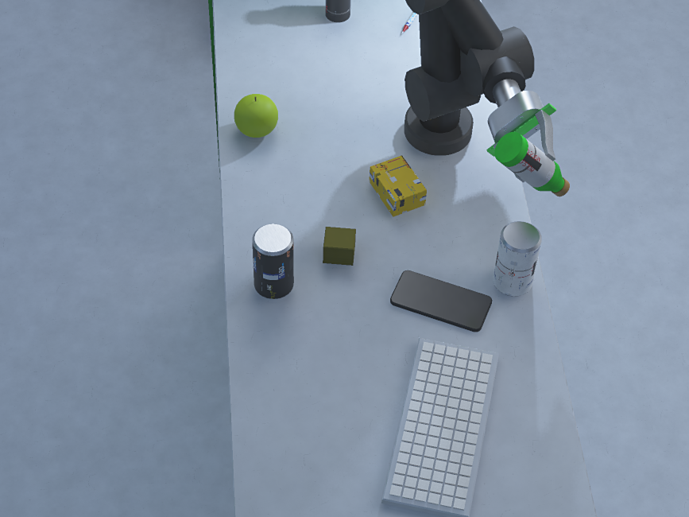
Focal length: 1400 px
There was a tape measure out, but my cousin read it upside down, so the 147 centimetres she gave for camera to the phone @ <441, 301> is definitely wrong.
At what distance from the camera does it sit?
around 230 centimetres

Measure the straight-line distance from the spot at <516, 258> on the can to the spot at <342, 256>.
around 30 centimetres

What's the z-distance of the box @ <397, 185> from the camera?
around 242 centimetres

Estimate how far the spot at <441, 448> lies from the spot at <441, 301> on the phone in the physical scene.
around 28 centimetres

